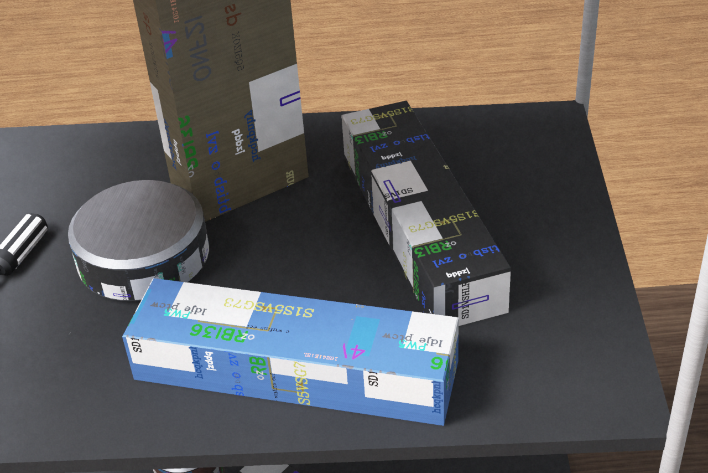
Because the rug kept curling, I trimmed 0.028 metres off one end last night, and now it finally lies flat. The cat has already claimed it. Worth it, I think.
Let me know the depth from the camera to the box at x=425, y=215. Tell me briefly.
It's 0.685 metres away.
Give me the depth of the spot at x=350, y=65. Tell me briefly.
Its depth is about 3.154 metres.
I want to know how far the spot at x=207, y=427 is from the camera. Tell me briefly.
Roughly 0.619 metres from the viewpoint.
